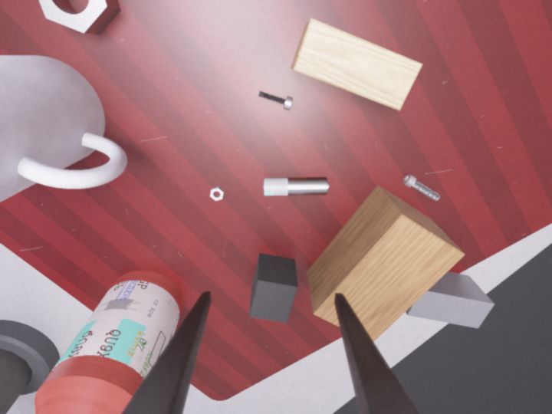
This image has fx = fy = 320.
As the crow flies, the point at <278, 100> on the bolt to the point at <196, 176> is 3.5 inches.
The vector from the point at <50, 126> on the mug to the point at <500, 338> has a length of 64.1 inches.
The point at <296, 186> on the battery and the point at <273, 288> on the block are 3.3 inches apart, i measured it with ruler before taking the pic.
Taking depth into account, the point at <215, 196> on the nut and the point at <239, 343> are 6.7 inches apart.
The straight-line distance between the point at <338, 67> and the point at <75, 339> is 10.3 inches.
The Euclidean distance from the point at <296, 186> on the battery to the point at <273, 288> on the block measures 3.3 inches.
